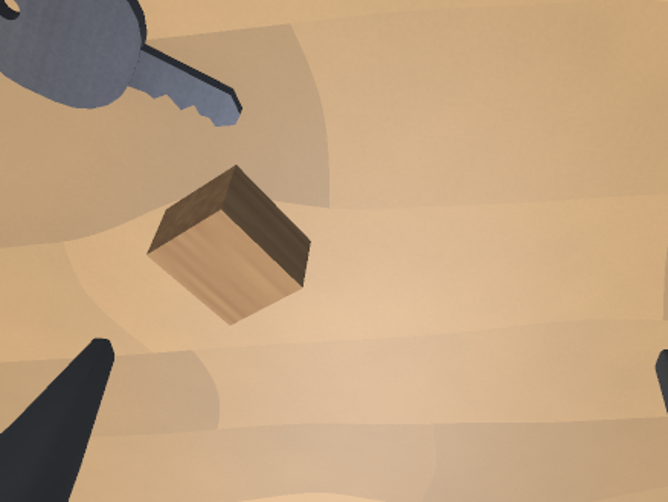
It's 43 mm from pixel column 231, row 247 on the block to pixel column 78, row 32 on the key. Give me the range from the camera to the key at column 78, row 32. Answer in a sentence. The depth of the key at column 78, row 32 is 119 mm.
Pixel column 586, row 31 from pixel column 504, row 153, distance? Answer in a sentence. A string stretched from pixel column 586, row 31 to pixel column 504, row 153 would measure 26 mm.
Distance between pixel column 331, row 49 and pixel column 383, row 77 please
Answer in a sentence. The segment joining pixel column 331, row 49 and pixel column 383, row 77 has a length of 10 mm.
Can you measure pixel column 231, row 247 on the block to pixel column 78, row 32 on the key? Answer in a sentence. Pixel column 231, row 247 on the block and pixel column 78, row 32 on the key are 43 mm apart.
